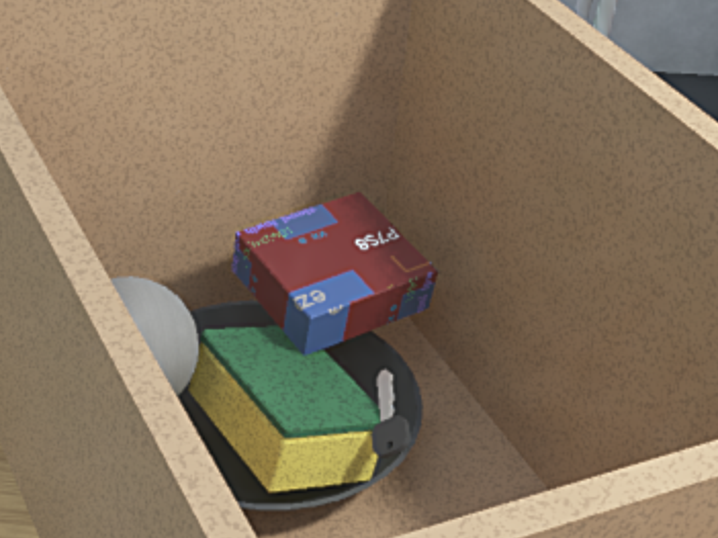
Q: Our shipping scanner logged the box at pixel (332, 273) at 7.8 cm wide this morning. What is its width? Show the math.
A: True span = 7.8 cm (as stated)
Answer: 7.8 cm
